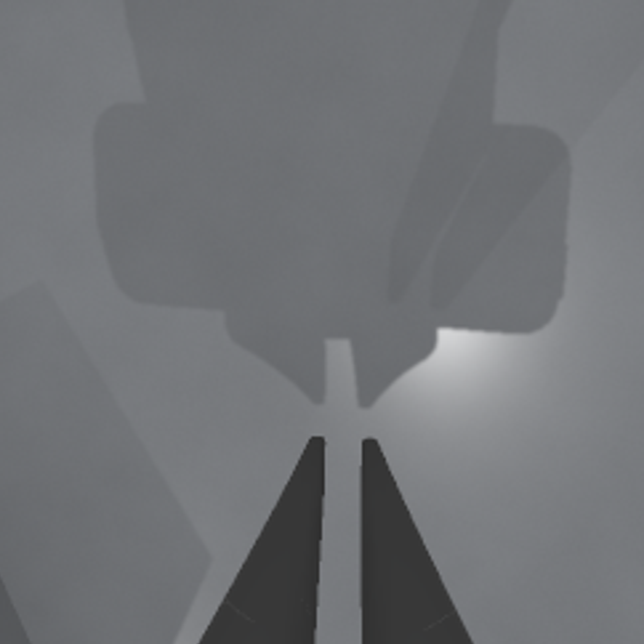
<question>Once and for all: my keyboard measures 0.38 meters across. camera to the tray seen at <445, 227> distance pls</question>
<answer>0.148 meters</answer>
